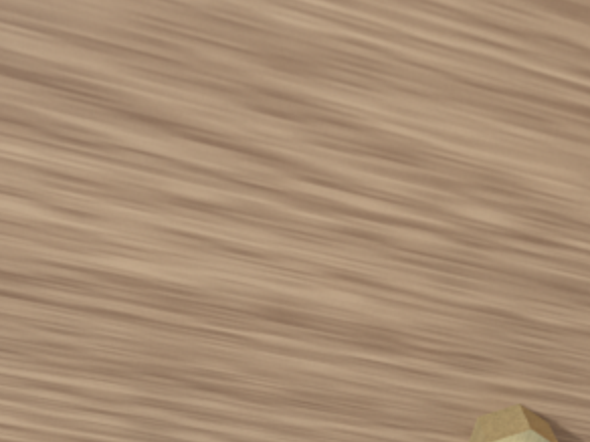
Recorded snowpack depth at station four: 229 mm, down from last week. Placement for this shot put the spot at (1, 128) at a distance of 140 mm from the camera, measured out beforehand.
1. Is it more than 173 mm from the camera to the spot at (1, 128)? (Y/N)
N
